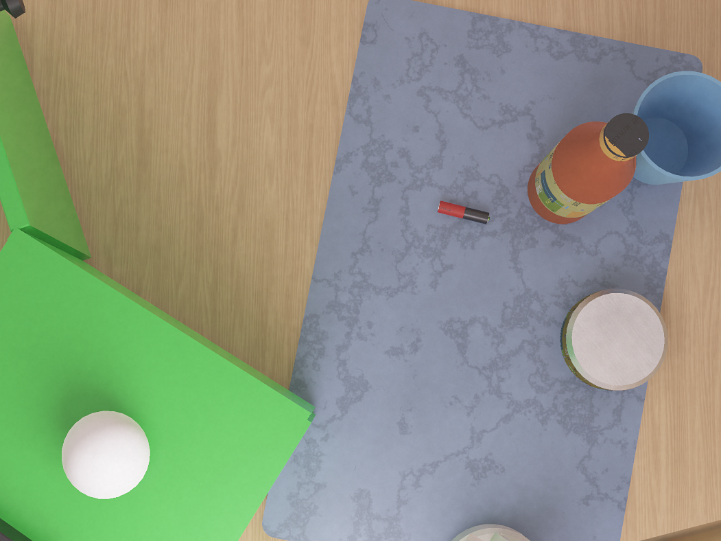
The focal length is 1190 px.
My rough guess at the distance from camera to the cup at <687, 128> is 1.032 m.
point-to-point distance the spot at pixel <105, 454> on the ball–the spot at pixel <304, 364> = 0.303 m
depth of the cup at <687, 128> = 1.039 m
